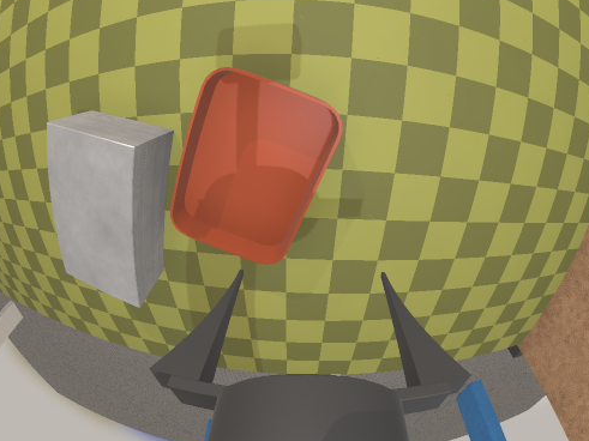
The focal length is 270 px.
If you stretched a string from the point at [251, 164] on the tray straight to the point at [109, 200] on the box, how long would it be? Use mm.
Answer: 138 millimetres.
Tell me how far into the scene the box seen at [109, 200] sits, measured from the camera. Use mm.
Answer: 200 millimetres.
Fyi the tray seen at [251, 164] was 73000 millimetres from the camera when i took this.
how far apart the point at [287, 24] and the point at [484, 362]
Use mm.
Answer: 2421 millimetres.
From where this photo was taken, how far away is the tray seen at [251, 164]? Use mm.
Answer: That 73000 millimetres doesn't fit this picture. I'd estimate 253 millimetres.
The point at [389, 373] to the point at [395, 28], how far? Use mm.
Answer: 1881 millimetres.
